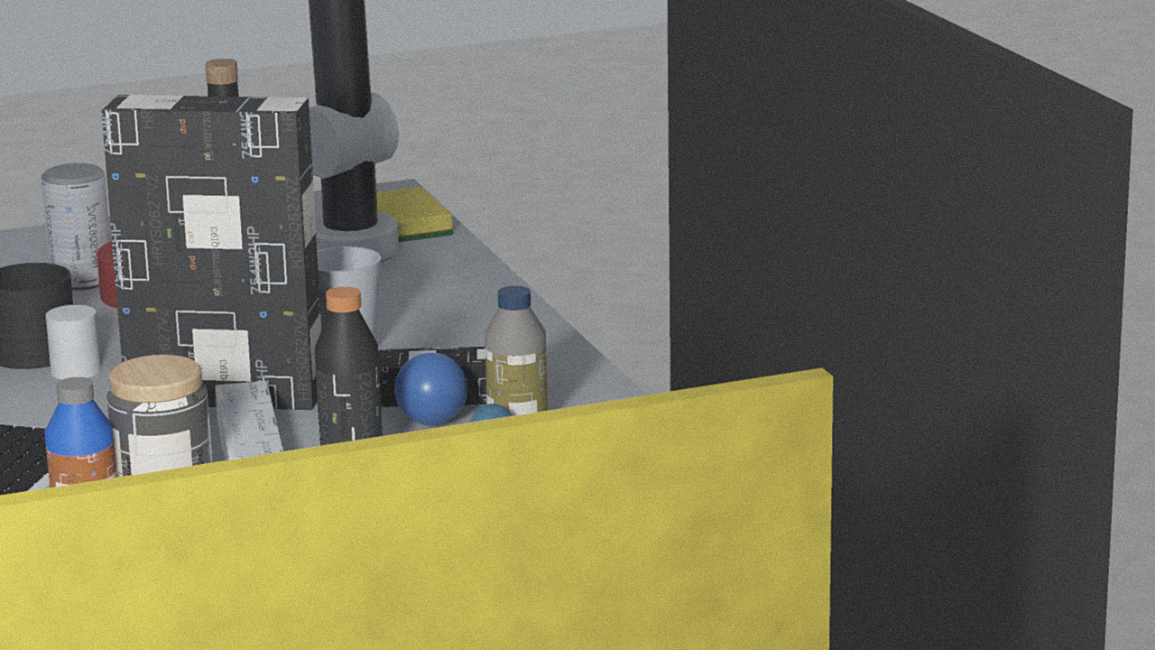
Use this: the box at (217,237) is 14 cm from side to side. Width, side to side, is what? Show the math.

Physical size = 14.0 cm, as given
So the width is 14.0 cm.
